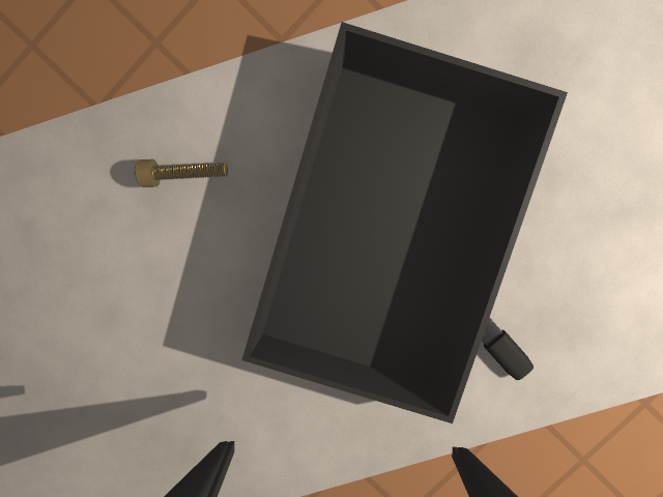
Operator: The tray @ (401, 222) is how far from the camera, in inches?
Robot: 9.5 in
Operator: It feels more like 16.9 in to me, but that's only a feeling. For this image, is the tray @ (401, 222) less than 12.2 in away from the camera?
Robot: yes
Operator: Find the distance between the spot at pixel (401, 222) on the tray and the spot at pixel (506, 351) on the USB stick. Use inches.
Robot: 3.7 in
